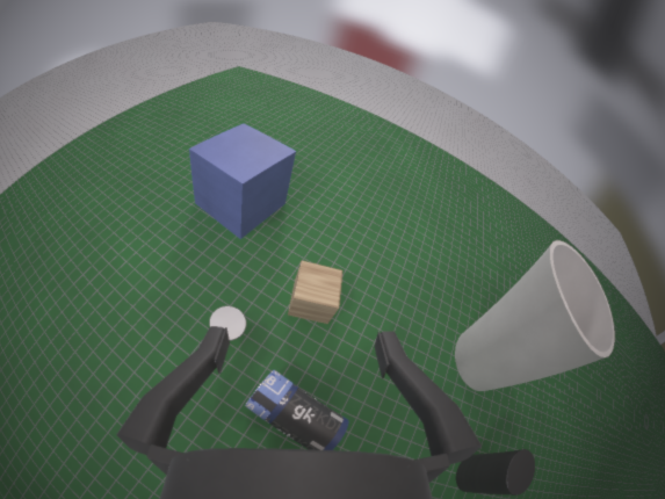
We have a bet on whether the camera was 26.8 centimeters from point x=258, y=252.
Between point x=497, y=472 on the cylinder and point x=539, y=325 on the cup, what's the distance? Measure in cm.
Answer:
9 centimeters
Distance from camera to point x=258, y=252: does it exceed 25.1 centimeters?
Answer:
Nope
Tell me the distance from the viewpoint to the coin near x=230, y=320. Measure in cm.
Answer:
16.1 centimeters
